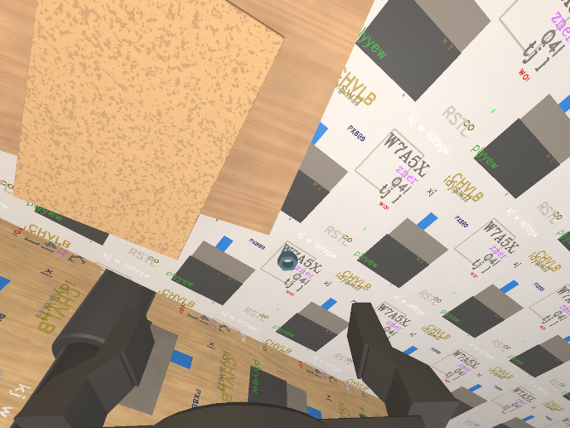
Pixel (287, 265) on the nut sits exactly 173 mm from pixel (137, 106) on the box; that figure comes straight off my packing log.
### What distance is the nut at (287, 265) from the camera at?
274 mm

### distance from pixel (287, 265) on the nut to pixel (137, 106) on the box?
173 mm

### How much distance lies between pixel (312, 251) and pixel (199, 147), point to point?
144 mm

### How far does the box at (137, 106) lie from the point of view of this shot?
156 mm

